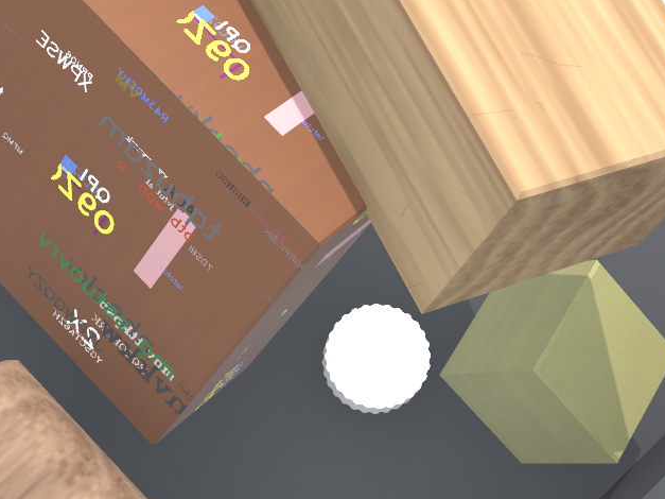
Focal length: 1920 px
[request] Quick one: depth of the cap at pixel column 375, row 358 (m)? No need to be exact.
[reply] 0.5
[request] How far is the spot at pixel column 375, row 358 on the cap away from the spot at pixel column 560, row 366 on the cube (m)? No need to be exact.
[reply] 0.06
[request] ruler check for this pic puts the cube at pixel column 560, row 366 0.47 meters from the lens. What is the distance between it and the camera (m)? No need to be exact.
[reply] 0.47
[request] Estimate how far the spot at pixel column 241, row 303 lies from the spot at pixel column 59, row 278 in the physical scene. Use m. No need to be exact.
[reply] 0.06
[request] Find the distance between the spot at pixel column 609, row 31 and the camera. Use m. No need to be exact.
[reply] 0.42
